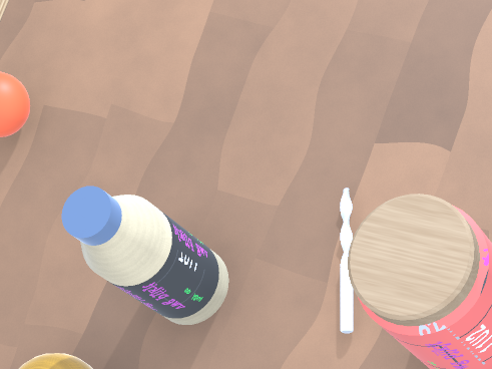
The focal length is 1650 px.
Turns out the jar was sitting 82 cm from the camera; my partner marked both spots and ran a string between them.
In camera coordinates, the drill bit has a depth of 98.2 cm.
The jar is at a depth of 82 cm.
